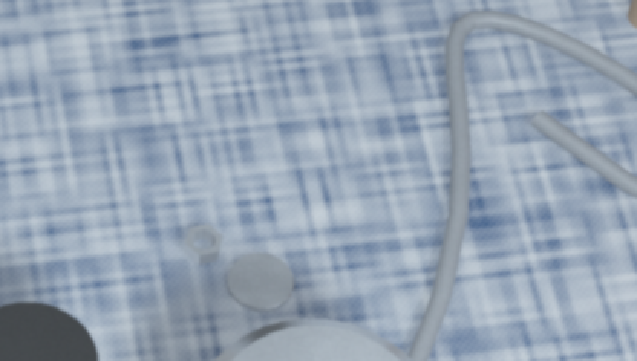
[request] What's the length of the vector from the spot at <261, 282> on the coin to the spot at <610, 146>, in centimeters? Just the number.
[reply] 11.6
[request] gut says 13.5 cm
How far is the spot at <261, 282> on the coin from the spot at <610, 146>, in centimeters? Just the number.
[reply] 11.6
